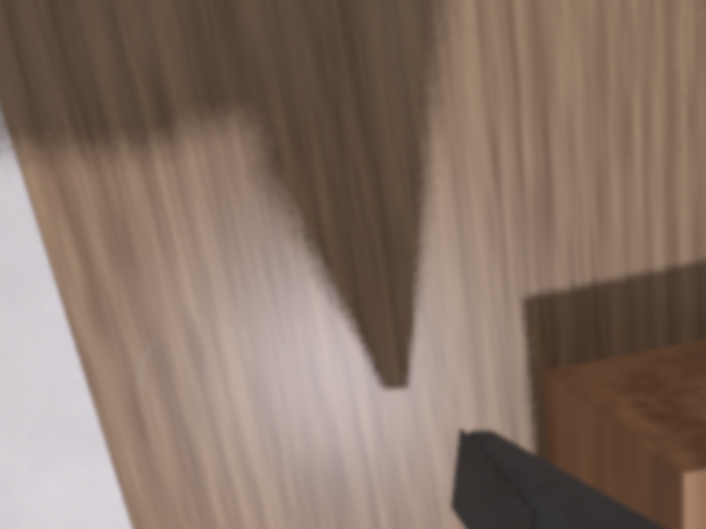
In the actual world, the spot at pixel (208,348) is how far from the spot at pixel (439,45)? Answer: About 7 cm.
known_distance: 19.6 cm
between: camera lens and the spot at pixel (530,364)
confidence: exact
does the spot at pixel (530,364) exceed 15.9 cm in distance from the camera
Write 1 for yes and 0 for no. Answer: 1
